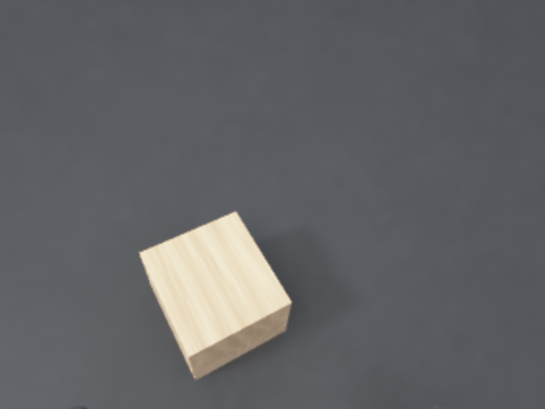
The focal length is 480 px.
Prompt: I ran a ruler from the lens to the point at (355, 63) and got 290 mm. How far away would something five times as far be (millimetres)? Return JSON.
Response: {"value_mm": 1450}

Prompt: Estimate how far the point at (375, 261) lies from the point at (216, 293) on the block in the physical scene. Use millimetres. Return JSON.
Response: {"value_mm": 79}

